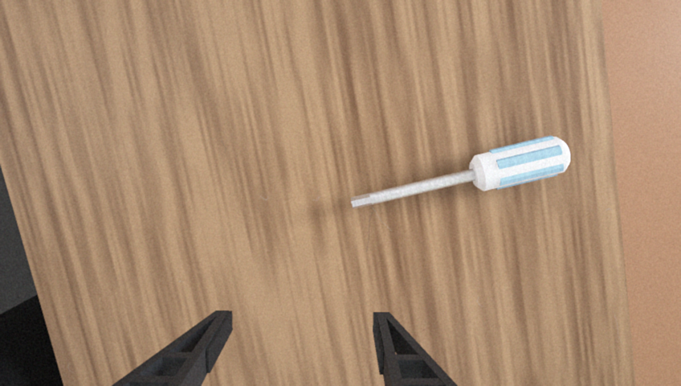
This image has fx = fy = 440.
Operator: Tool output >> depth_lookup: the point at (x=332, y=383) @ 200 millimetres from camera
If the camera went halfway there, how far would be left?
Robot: 100 millimetres
